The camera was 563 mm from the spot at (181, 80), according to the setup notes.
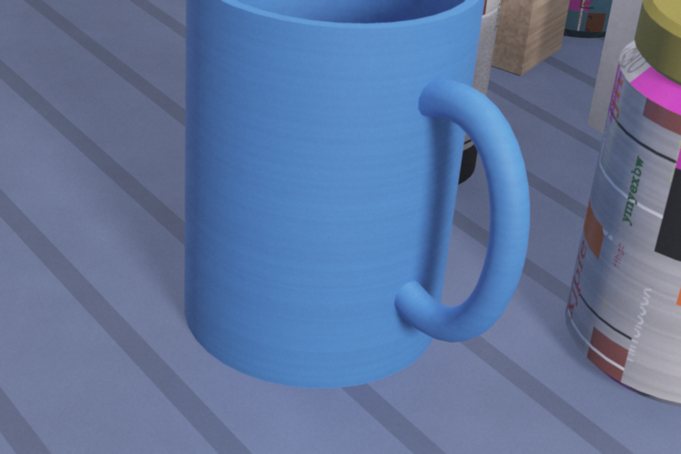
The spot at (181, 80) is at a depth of 563 mm.
